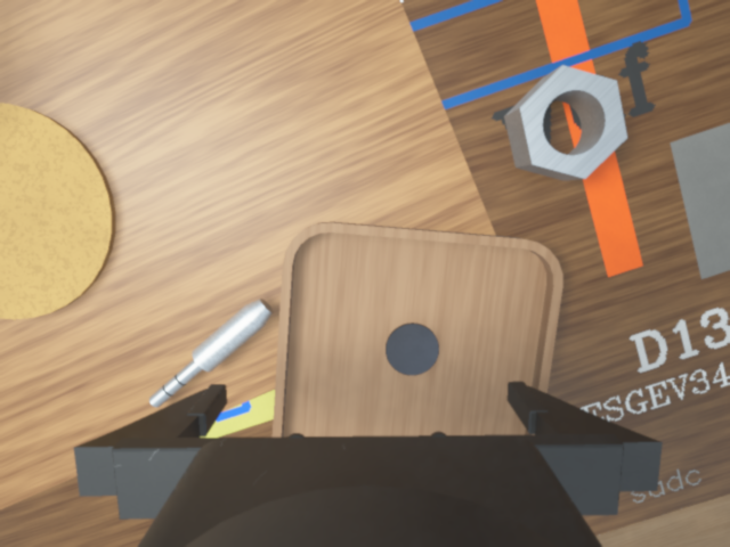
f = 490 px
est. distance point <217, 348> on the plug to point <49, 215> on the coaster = 9 cm
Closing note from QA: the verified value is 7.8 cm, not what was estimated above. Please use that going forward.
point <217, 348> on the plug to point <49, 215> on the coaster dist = 7.8 cm
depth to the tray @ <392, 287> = 18.5 cm
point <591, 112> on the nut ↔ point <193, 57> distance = 14.3 cm
